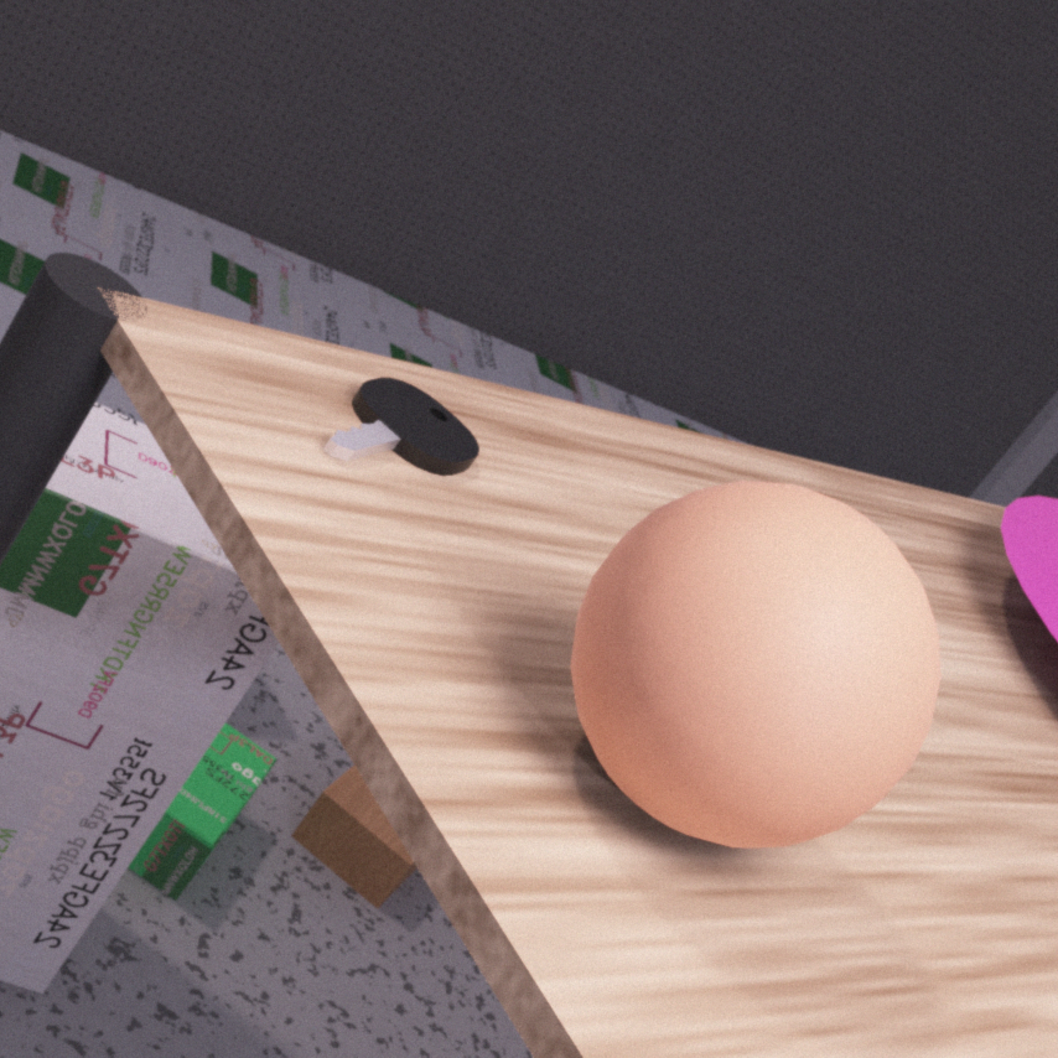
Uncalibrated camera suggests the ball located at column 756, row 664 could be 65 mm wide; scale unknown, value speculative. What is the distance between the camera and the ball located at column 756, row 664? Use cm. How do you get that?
True size ≈ 5.5 cm
Edges: (581, 722), (929, 606)
Size in pixels = √((929 - 581)² + (722 - 606)²) = 367 px
Focal length ≈ 1970 px
Depth = focal length × true size / size in pixels = 1970 × 5.5 / 367 = 29.5 cm
